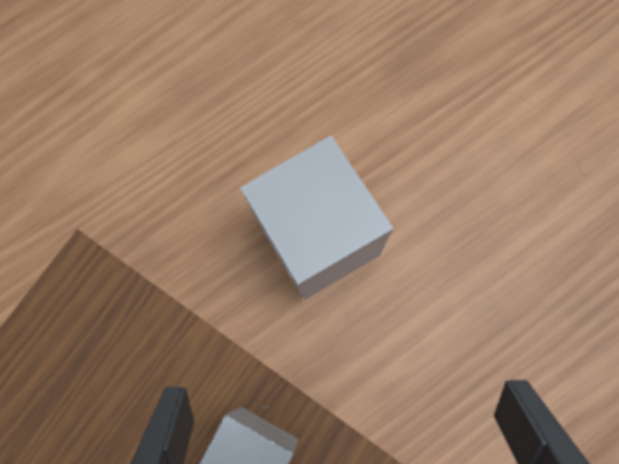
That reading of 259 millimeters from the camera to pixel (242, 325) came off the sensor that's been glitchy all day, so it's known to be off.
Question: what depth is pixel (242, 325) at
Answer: 225 millimeters

